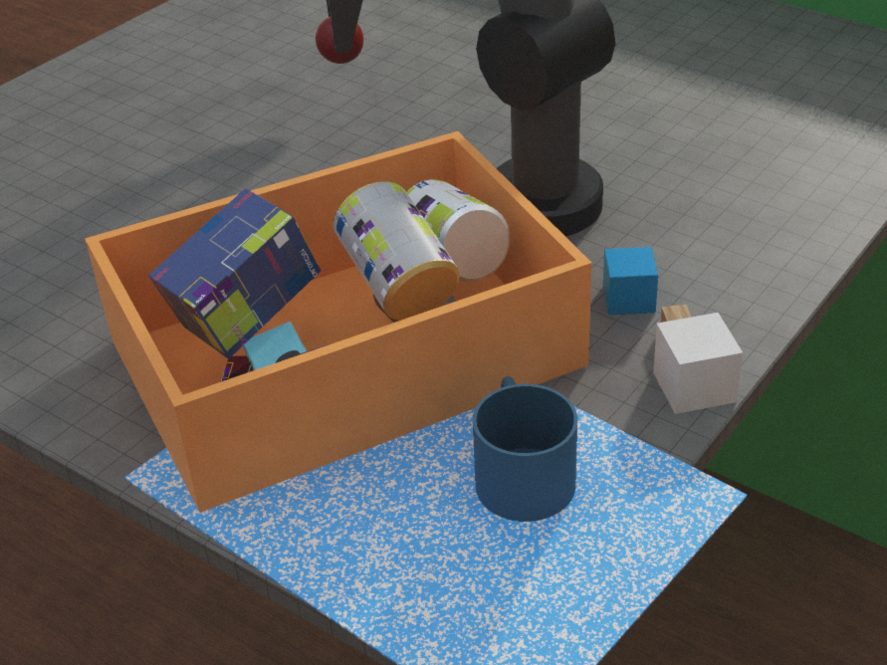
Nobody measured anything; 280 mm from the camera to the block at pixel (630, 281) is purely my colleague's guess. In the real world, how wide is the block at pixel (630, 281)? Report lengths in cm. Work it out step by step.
Distance from the camera ≈ 128.2 cm
Edges: (603, 282), (657, 279)
Span in the image = √((657 − 603)² + (282 − 279)²) = 54 px
Focal length ≈ 1320 px
Physical span = distance from the camera × span in the image ÷ focal length = 128.2 × 54 ÷ 1320 = 5.2 cm
